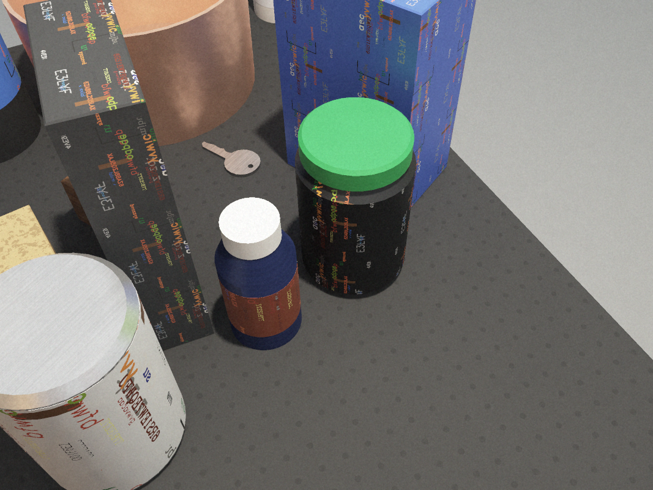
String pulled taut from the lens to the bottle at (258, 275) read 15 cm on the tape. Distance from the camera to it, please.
15 cm
